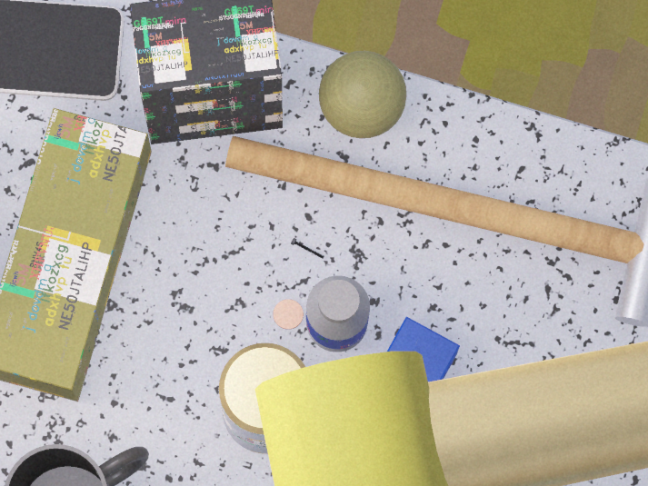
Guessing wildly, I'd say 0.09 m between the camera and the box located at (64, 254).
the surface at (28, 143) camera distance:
2.25 m
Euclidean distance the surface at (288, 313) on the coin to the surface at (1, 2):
0.33 m
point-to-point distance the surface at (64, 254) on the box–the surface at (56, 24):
0.2 m
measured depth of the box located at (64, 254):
2.17 m
